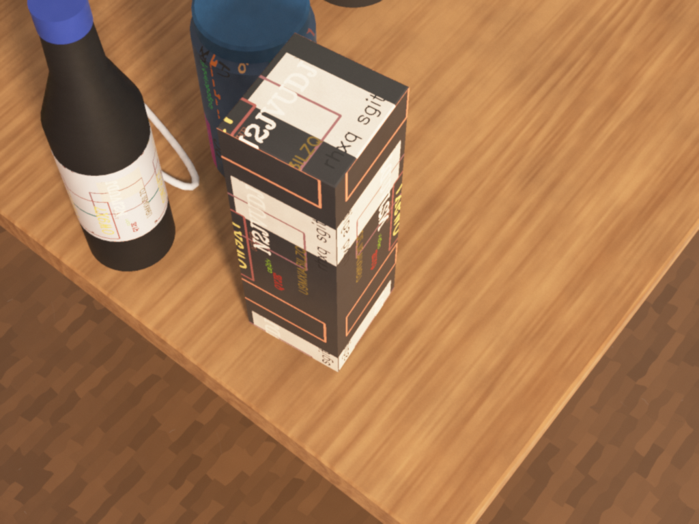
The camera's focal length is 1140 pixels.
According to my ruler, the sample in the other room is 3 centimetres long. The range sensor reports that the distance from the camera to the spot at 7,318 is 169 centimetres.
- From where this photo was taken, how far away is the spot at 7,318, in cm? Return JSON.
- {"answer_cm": 169}
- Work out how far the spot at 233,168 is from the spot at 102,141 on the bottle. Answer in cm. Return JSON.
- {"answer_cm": 10}
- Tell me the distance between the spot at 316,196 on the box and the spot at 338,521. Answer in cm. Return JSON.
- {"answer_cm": 105}
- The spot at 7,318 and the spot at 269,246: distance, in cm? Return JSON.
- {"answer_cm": 116}
